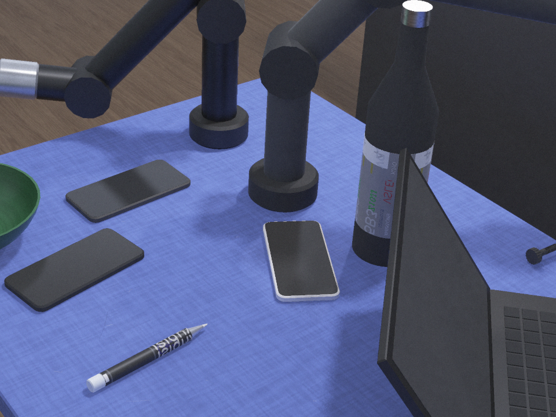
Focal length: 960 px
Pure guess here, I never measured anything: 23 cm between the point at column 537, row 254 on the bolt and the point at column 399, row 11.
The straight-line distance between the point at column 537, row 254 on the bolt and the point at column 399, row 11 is 56 cm.
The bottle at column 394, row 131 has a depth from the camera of 101 cm.
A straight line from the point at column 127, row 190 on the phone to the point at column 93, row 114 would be 16 cm long.
